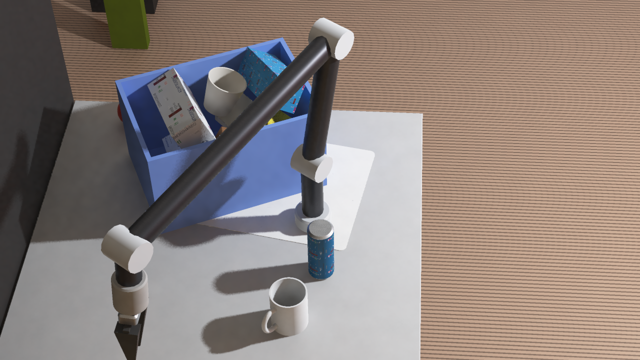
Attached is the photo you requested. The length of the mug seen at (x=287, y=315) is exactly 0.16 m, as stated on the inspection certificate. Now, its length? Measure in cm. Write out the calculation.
True size ≈ 16.0 cm, as given
So the length is 16.0 cm.
